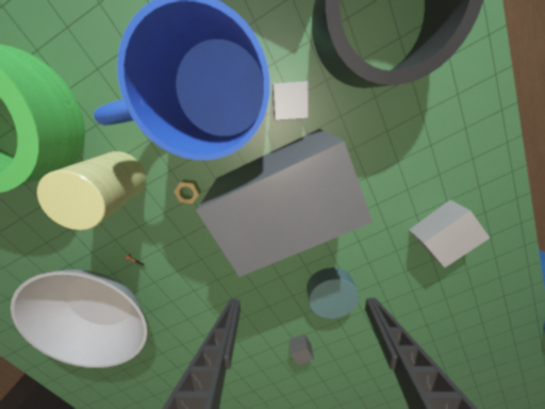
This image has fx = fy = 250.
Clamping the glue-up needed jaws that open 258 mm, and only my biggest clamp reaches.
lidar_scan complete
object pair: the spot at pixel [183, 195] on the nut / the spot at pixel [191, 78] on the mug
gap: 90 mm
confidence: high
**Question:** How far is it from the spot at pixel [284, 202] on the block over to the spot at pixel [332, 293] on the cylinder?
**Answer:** 132 mm

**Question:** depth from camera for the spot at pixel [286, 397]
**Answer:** 325 mm

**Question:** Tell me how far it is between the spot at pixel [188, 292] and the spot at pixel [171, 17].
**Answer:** 228 mm

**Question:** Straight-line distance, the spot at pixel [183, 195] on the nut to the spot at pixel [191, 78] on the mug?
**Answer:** 90 mm

